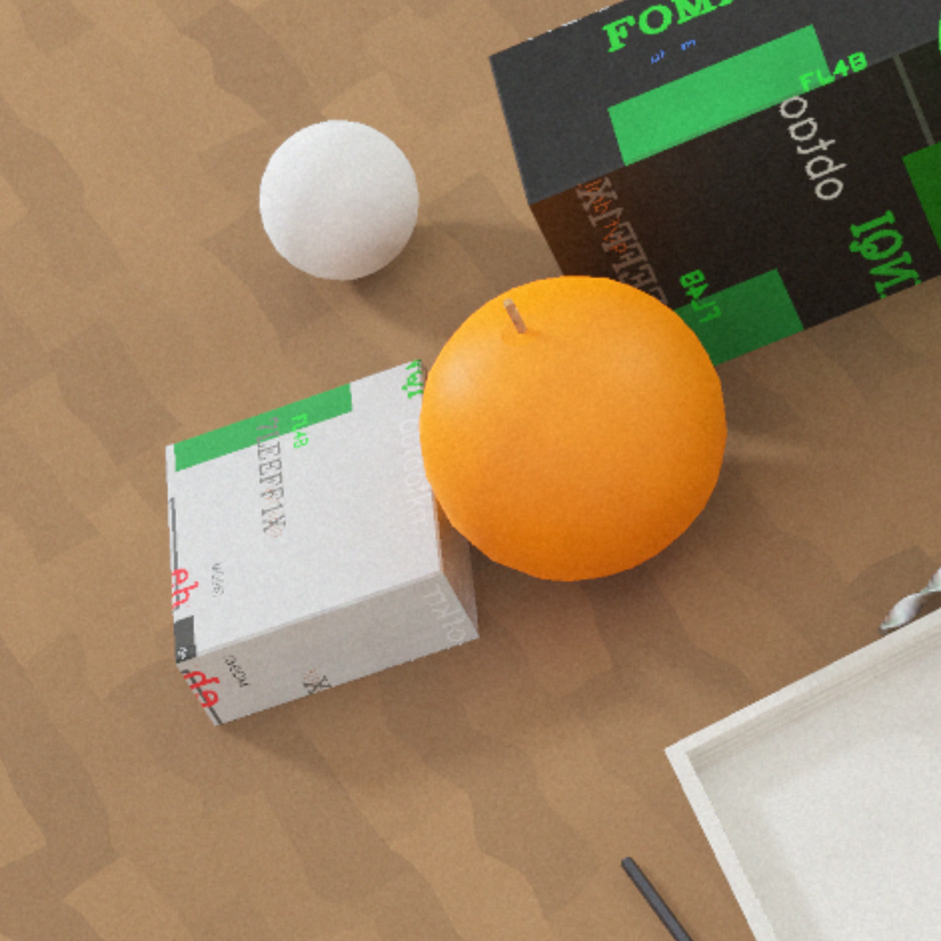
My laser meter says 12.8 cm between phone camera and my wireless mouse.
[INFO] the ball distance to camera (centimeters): 126.2
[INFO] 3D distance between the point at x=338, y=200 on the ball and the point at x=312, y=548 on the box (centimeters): 12.5
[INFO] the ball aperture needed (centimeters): 4.4
